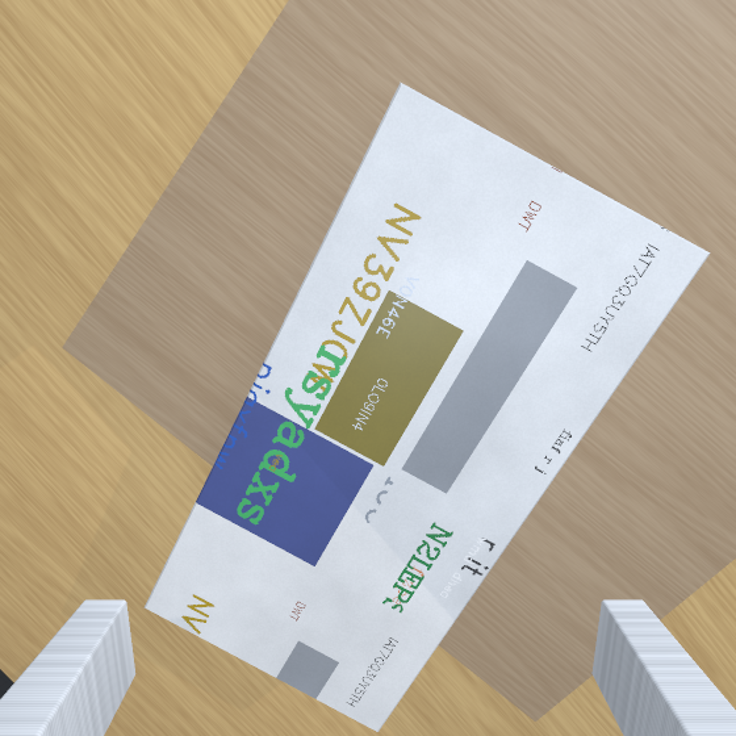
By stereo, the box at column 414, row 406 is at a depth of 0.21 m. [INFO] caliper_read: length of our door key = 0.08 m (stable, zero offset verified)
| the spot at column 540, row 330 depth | 0.2 m |
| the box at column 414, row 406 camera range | 0.21 m |
